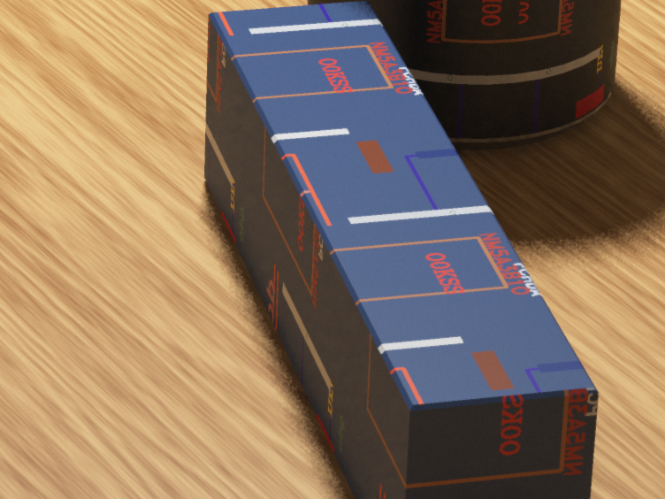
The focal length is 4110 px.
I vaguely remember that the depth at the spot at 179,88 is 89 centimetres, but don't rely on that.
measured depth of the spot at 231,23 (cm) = 91.3
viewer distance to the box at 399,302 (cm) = 80.6
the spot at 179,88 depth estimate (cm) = 97.9
